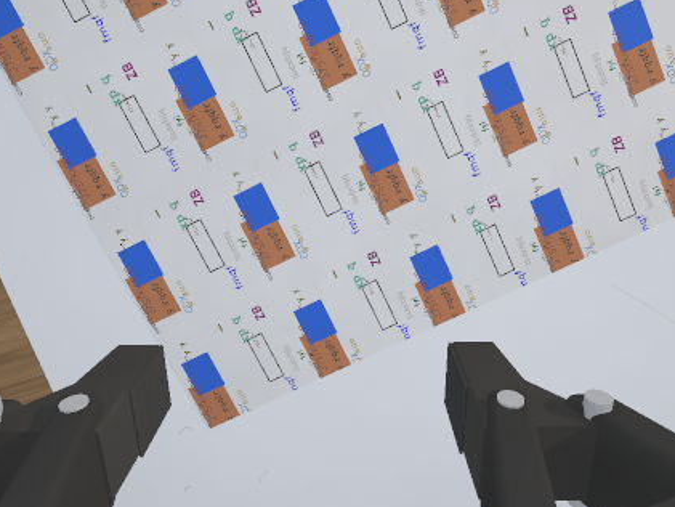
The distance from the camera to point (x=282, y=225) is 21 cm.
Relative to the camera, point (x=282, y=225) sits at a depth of 21 cm.
